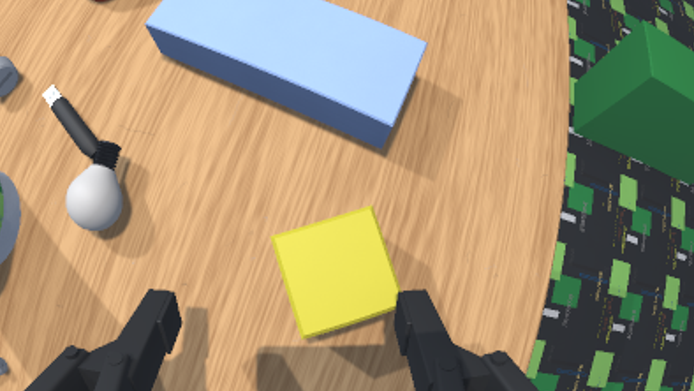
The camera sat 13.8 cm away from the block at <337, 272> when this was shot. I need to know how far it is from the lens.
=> 13.8 cm
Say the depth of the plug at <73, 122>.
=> 16.6 cm
